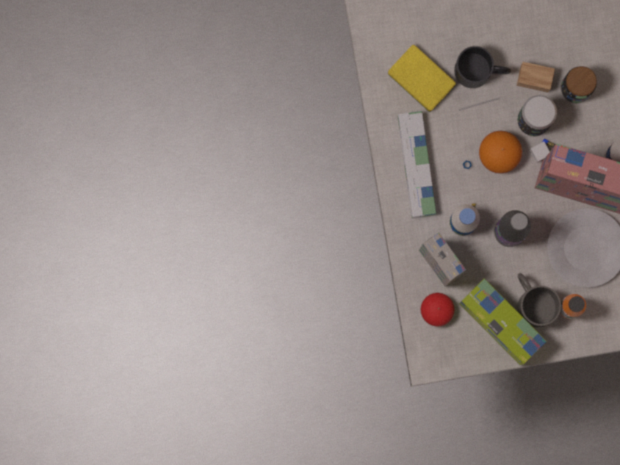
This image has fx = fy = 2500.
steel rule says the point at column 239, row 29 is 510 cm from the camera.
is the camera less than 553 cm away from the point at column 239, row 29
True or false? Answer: True
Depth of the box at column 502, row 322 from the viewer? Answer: 429 cm
